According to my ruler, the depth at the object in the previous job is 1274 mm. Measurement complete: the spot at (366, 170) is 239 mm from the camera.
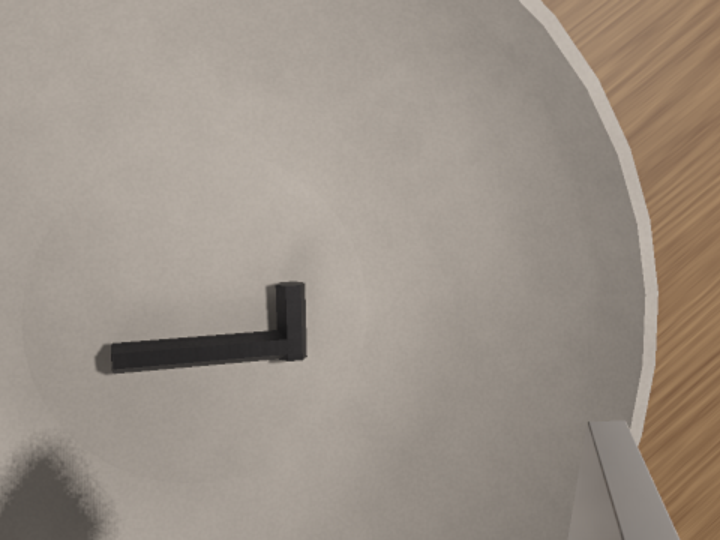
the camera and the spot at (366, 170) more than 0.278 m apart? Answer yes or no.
no
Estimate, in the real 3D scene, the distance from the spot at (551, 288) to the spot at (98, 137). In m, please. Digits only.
0.118
